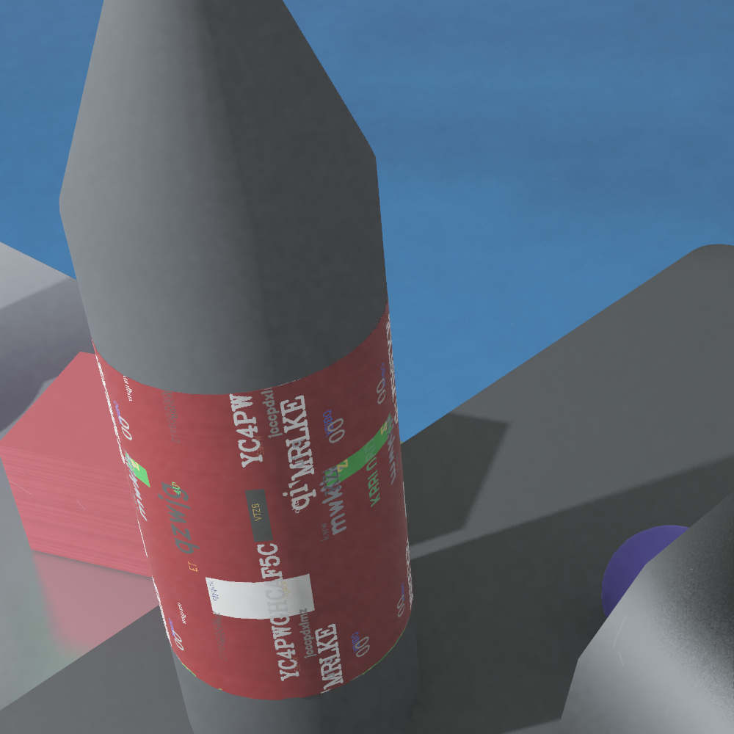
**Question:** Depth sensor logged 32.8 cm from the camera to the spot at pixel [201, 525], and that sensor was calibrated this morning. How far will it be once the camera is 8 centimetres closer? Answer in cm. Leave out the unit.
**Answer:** 24.8

